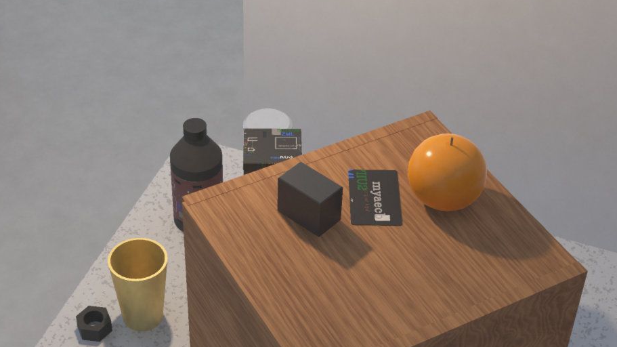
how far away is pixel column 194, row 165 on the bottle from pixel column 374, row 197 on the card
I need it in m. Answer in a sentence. It's about 0.33m.
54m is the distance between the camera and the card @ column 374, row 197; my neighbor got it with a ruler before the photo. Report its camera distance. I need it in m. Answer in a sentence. About 1.31m, going by the photo. Is 54m a typo?
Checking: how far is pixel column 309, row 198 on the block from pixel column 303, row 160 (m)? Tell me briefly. 0.12m or so.
